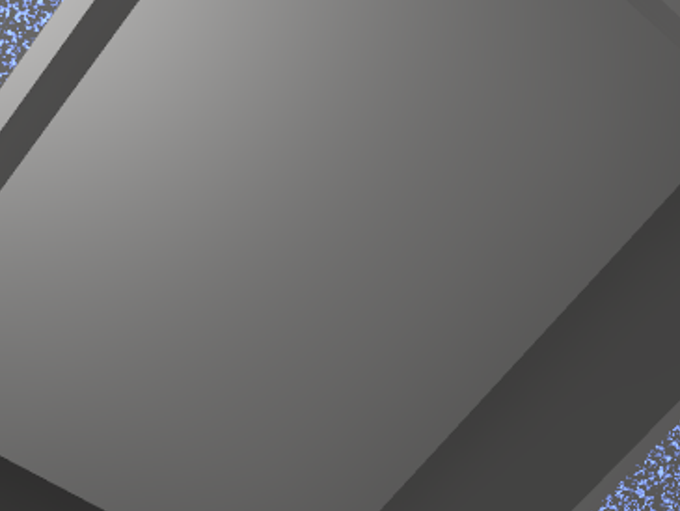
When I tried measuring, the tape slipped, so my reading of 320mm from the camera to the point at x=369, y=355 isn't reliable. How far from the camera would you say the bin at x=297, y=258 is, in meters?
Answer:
0.25
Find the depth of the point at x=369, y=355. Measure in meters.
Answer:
0.261
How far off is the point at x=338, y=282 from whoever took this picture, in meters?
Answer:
0.253
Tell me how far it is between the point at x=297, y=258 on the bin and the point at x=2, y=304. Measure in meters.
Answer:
0.076
